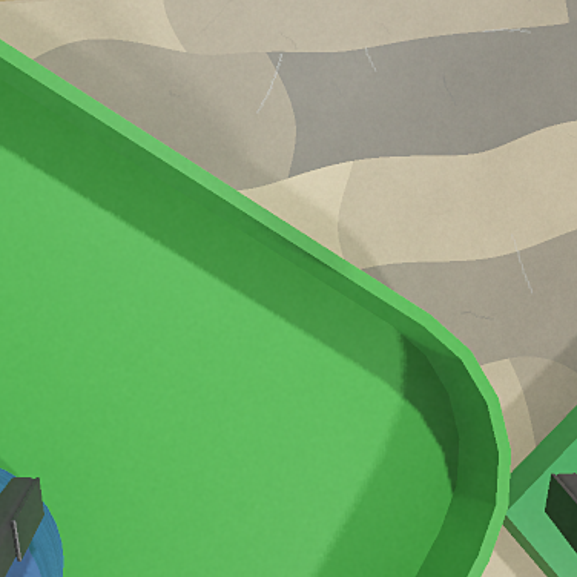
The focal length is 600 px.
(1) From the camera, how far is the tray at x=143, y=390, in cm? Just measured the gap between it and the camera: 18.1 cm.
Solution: 18.1 cm
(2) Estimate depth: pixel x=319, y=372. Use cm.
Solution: 19.5 cm
